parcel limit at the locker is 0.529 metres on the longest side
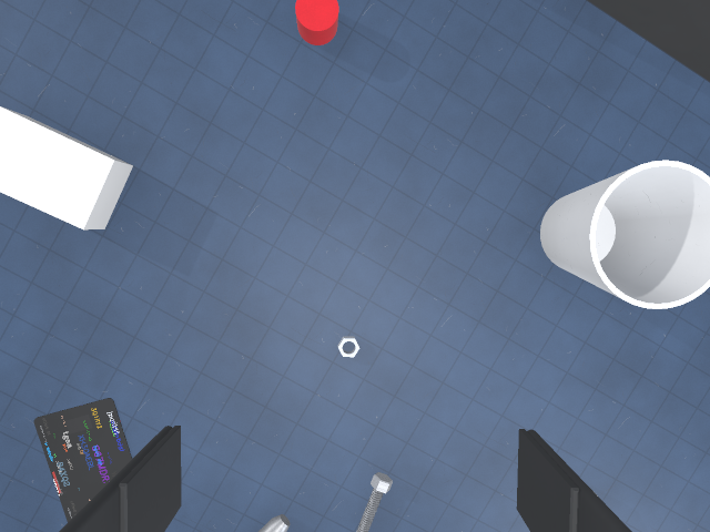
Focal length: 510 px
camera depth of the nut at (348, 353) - 0.348 metres.
